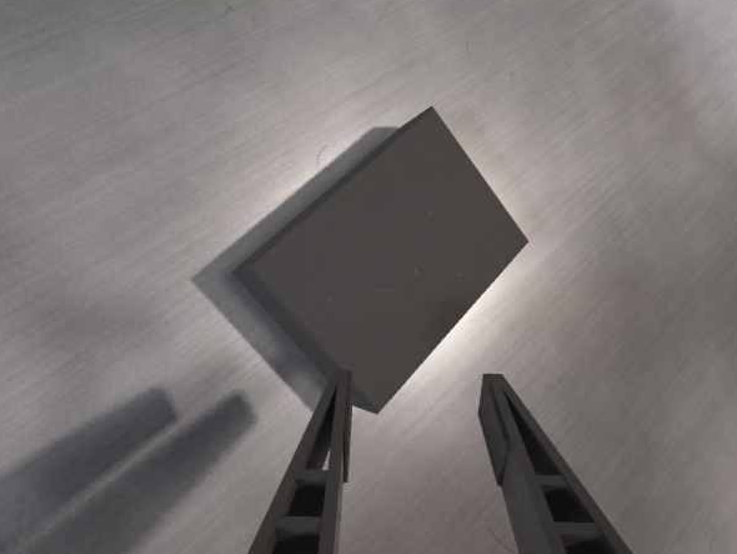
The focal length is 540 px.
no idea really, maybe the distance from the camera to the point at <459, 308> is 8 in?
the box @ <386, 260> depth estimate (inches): 6
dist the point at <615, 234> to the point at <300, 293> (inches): 6
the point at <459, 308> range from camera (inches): 6
